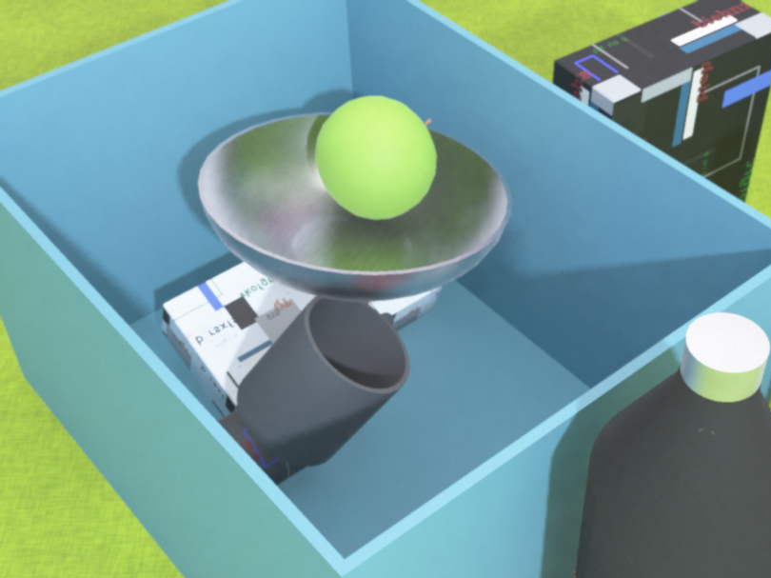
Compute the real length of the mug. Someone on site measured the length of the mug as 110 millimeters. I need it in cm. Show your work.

Real size = 11.0 cm (given)
So the length is 11.0 cm.
